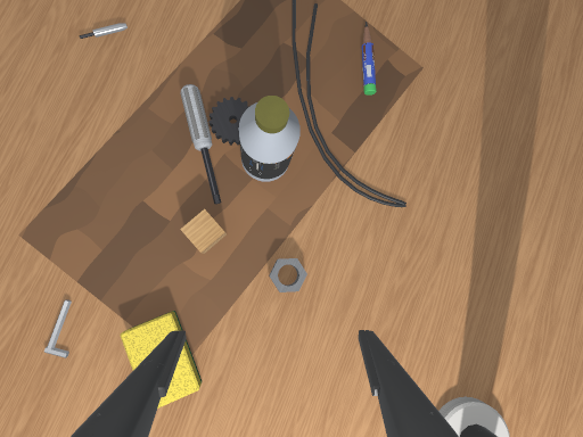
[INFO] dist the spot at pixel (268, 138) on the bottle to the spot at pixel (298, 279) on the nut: 18 centimetres.
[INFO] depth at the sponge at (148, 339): 42 centimetres.
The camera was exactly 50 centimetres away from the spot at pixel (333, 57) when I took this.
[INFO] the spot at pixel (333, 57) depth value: 50 centimetres.
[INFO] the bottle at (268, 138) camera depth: 35 centimetres.
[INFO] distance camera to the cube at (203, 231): 42 centimetres.
